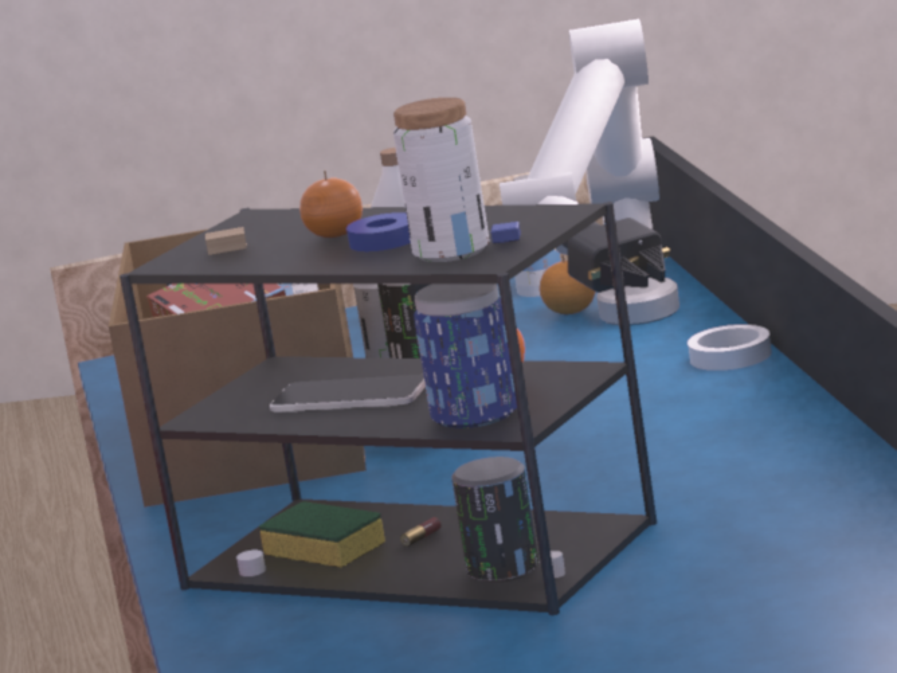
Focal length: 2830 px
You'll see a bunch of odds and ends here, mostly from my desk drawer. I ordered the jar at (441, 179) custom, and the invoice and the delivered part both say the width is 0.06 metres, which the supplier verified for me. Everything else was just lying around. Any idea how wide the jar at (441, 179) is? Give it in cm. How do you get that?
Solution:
True size = 6.0 cm (from the question)
No estimate is needed, so the answer is 6.0 cm.
